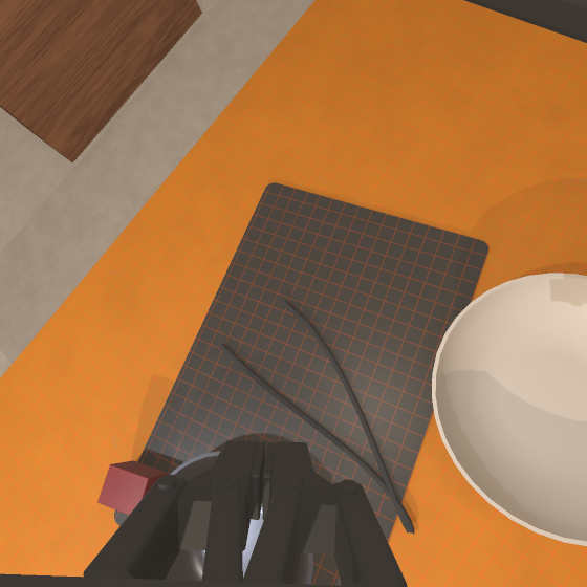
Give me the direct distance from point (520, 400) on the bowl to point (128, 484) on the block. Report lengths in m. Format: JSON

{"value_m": 0.339}

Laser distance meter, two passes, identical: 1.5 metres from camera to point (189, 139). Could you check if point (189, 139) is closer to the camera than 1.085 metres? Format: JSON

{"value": false}

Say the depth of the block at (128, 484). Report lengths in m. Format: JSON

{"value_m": 0.36}

